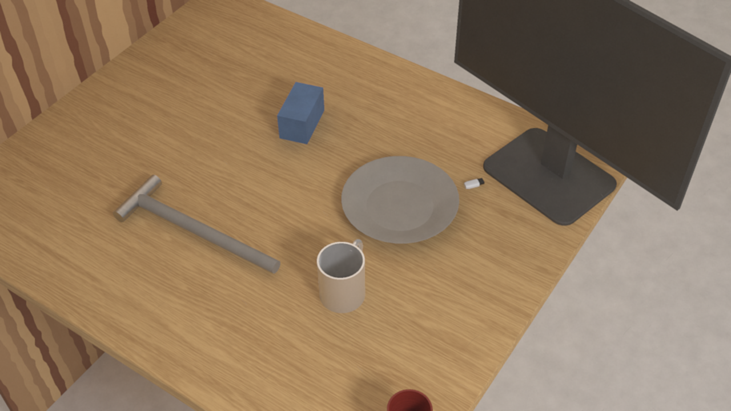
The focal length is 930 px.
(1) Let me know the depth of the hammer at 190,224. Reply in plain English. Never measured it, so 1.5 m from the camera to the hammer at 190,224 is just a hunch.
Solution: I'd estimate 1.7 m.
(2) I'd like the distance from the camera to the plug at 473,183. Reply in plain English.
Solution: 1.8 m from the camera.
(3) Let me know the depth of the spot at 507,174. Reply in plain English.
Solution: 1.8 m.
